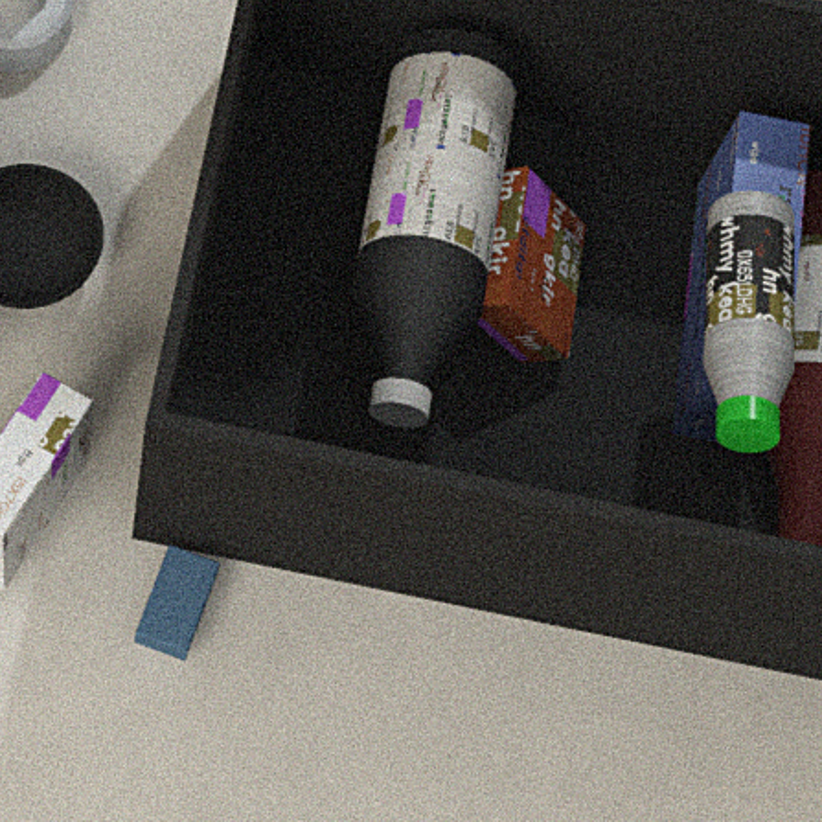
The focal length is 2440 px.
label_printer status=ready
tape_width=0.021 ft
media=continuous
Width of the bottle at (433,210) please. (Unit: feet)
It's about 0.2 ft across.
